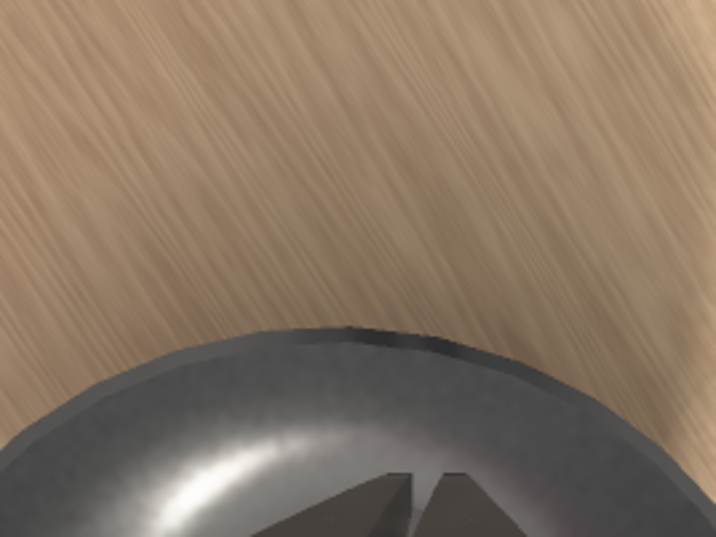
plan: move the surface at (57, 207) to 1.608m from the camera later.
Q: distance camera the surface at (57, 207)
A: About 0.212m.
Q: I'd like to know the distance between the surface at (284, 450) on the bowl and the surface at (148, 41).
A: About 0.101m.
